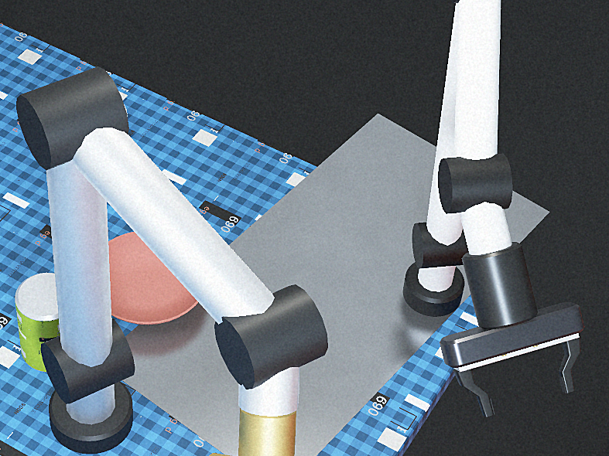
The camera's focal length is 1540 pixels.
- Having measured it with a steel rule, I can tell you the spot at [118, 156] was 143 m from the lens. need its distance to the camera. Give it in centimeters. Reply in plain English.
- It looks closer to 143 centimeters, so I'd double-check that 143 m.
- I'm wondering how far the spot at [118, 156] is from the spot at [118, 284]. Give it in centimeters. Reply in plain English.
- My estimate is 56 centimeters.
